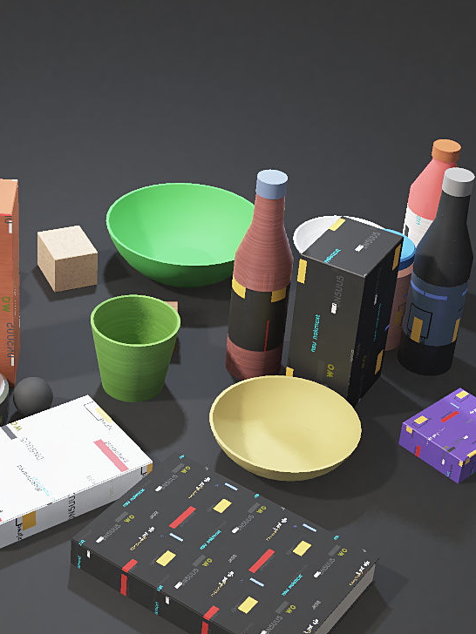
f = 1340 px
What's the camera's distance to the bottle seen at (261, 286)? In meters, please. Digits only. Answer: 1.353
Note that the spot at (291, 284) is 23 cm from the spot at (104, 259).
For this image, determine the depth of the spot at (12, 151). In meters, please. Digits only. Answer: 1.838
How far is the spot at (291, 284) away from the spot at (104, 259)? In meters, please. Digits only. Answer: 0.23
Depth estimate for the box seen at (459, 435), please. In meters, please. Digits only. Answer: 1.355
